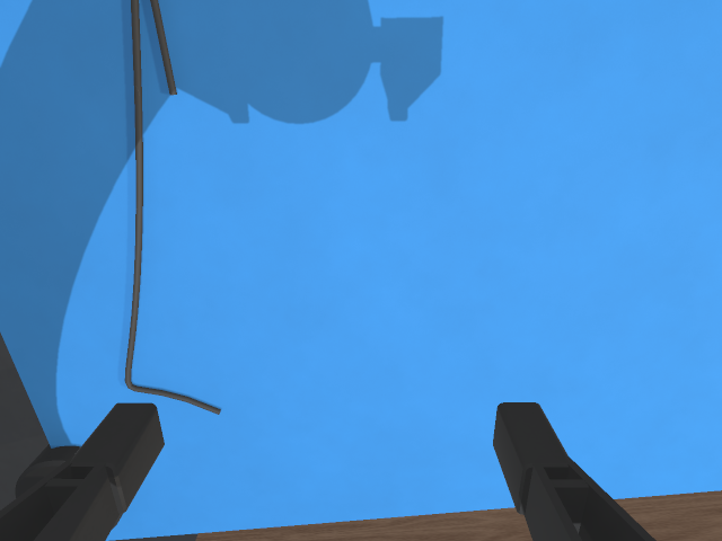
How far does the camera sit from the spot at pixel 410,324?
13.6in
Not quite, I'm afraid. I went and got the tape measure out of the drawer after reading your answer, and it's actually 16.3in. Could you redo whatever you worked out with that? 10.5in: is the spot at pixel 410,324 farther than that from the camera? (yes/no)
yes
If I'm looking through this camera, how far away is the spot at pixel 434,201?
14.7in
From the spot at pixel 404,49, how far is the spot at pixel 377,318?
8.8in
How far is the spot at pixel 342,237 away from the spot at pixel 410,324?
4.1in
